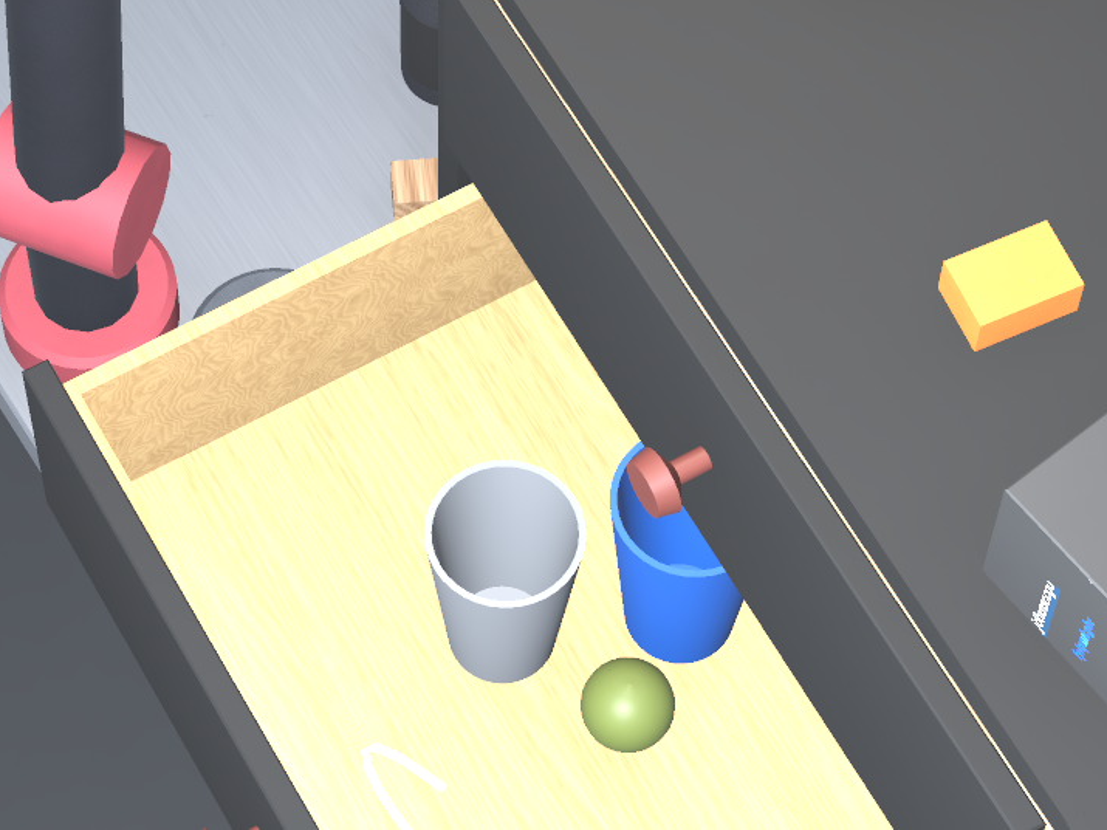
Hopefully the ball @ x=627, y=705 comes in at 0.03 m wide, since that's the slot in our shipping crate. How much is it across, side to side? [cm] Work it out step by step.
Distance from the camera ≈ 173.4 cm
Endpoints: (581, 704), (674, 704)
Size in pixels = 674 − 581 = 93 px
Focal length ≈ 4160 px
Physical size = distance from the camera × size in pixels ÷ focal length = 173.4 × 93 ÷ 4160 = 3.9 cm
